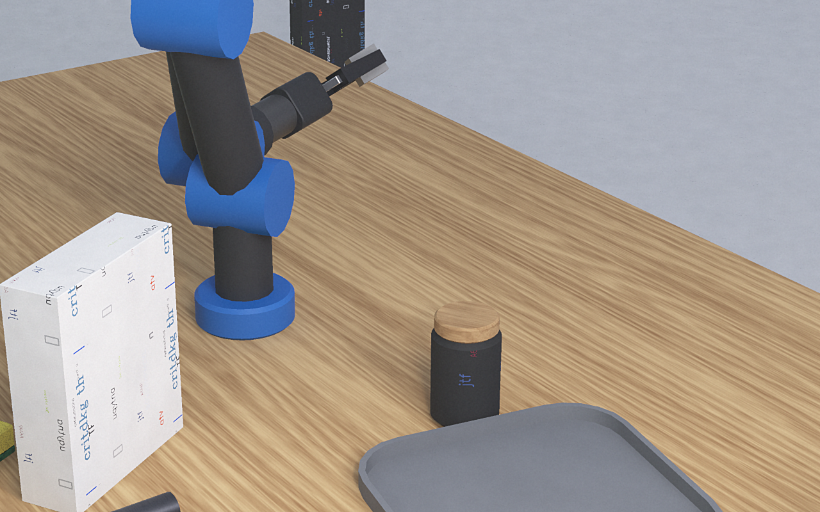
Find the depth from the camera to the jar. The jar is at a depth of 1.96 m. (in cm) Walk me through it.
Distance from the camera ≈ 196.0 cm, as given
No estimate is needed, so the answer is 196.0 cm.
